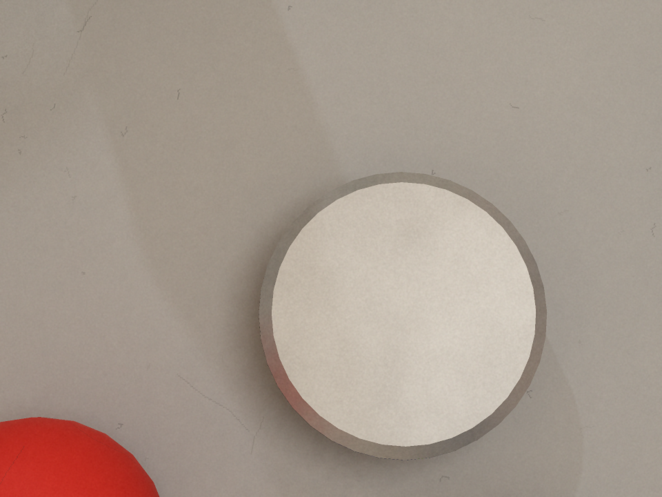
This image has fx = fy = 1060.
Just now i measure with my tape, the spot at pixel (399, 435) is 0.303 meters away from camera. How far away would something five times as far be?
1.515 meters
